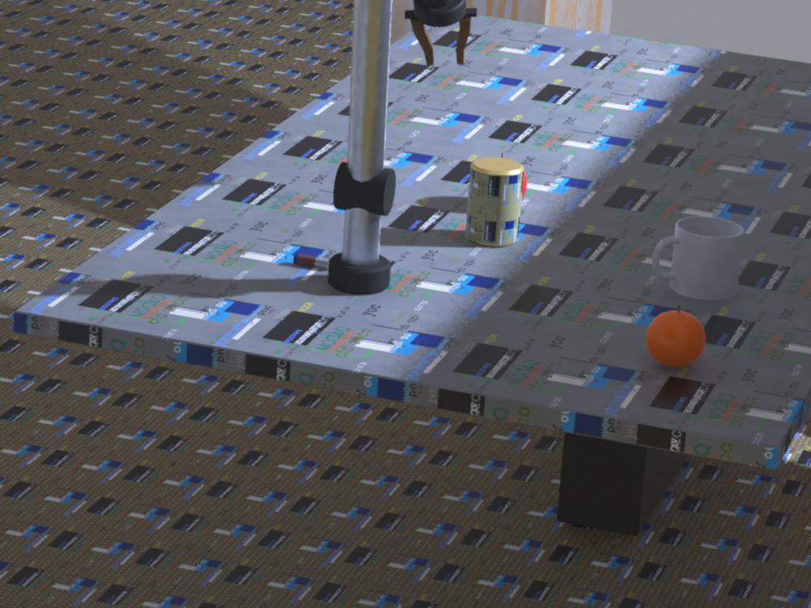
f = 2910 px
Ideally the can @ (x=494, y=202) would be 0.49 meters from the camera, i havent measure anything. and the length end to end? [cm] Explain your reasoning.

Depth ~ 400.9 cm
Opposite edges: (491, 247), (498, 157)
Span in the image = sqrt((498 - 491)**2 + (247 - 157)**2) = 90 px
Real span = depth * span in the image / focal length = 400.9 * 90 / 2910 = 12.4 cm
